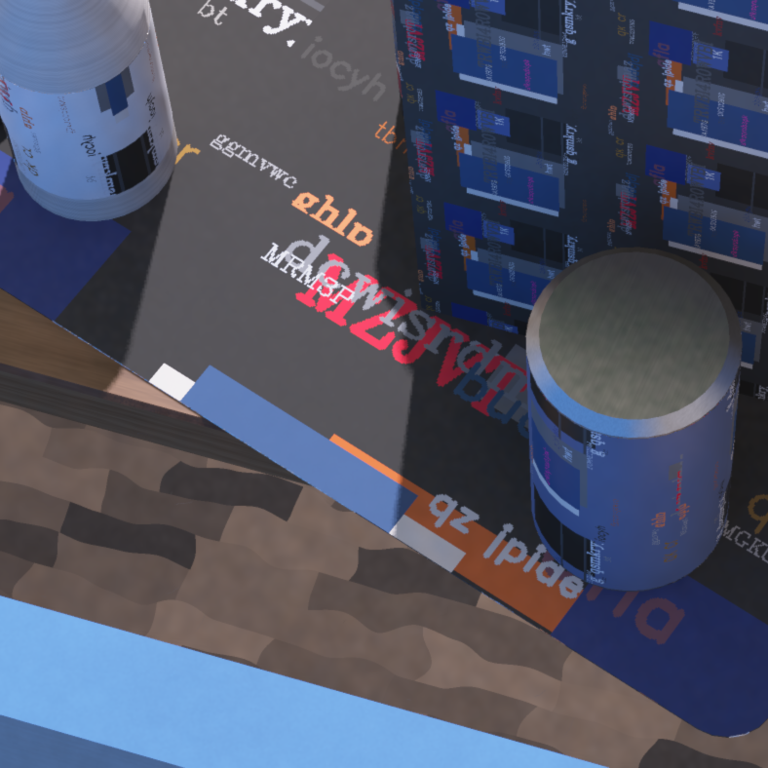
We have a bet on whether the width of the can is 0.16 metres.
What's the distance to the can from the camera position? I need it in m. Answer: 1.001 metres
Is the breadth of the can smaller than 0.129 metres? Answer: yes
